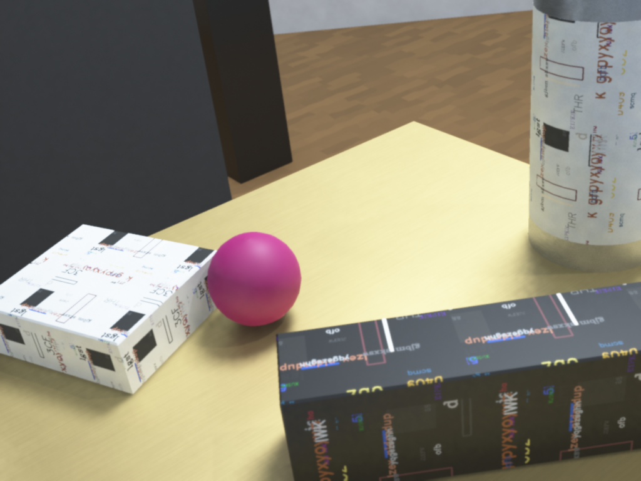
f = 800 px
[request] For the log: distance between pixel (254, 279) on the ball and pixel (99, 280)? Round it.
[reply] 8 centimeters
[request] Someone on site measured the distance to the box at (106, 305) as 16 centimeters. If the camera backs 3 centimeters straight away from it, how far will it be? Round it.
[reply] 19 centimeters
